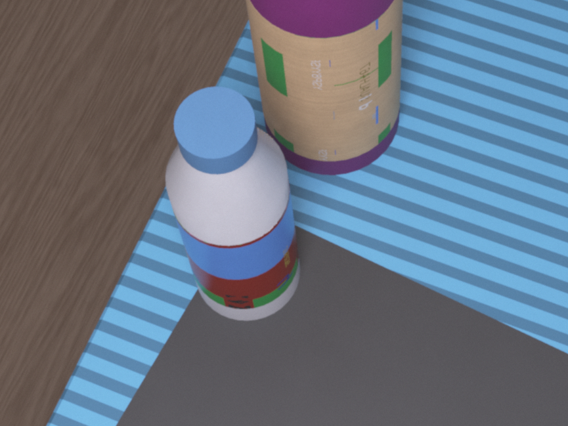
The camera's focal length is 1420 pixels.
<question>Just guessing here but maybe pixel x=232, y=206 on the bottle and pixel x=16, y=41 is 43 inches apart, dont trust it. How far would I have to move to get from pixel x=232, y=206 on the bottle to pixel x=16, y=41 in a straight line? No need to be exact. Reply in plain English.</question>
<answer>The vector from pixel x=232, y=206 on the bottle to pixel x=16, y=41 has a length of 52 inches.</answer>
